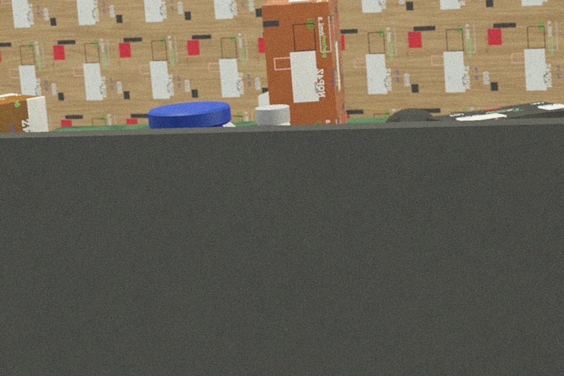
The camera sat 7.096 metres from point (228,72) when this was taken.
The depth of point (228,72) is 7.096 metres.
